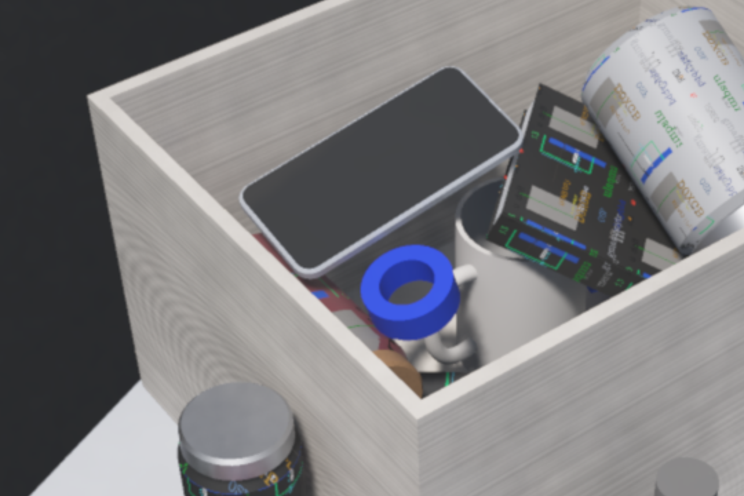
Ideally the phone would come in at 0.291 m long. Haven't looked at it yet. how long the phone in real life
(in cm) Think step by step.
Depth ≈ 100.8 cm
Edge pixels: (269, 239), (491, 100)
Size in the image = √((491 − 269)² + (239 − 100)²) = 262 px
Focal length ≈ 1760 px
Physical size = depth × size in the image / focal length = 100.8 × 262 / 1760 = 15.0 cm
